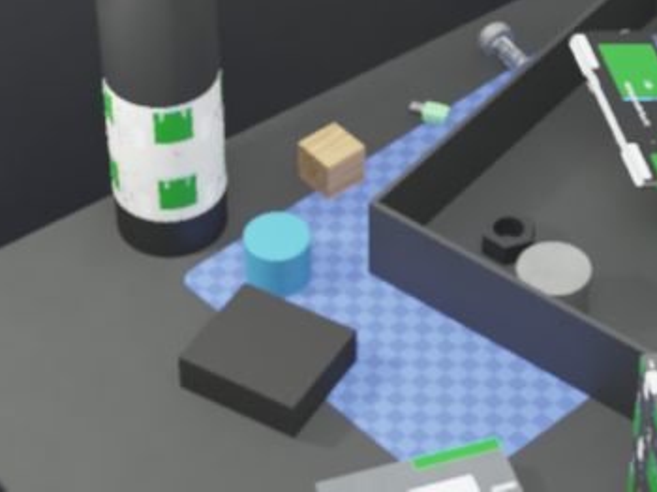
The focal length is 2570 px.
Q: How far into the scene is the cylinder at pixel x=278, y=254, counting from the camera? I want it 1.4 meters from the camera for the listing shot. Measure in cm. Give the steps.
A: Actual span ~ 5.0 cm
Edges: (244, 254), (310, 254)
Span in the image = 310 - 244 = 66 px
Distance from the camera = focal length * actual span / span in the image = 2570 * 5.0 / 66 = 194.7 cm
